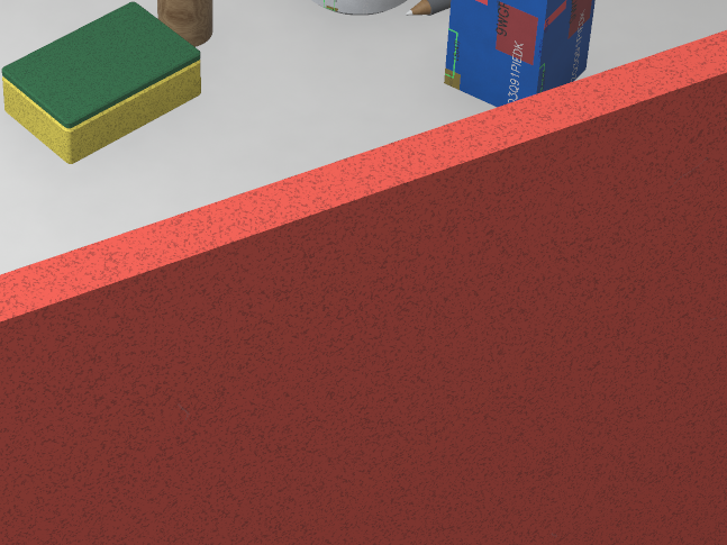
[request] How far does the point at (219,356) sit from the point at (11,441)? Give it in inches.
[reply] approx. 3.1 inches
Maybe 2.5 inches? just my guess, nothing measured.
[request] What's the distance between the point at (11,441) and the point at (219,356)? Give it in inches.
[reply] approx. 3.1 inches
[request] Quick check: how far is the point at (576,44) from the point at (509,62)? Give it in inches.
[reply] approx. 2.2 inches
